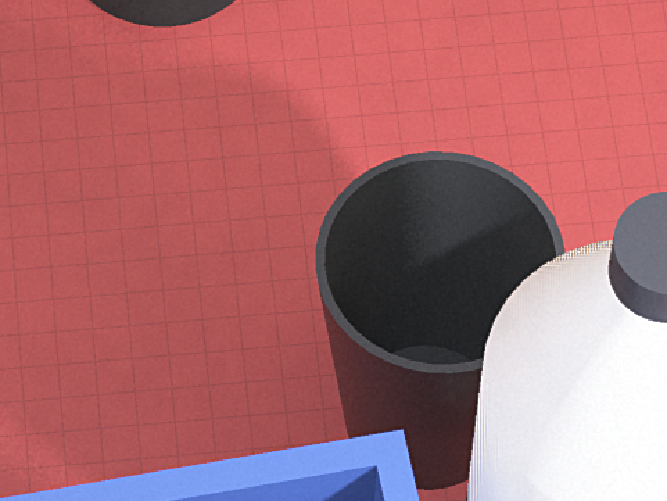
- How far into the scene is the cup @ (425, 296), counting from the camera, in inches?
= 48.9
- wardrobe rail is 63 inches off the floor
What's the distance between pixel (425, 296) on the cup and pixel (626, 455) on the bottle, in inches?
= 10.8
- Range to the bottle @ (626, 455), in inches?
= 38.4
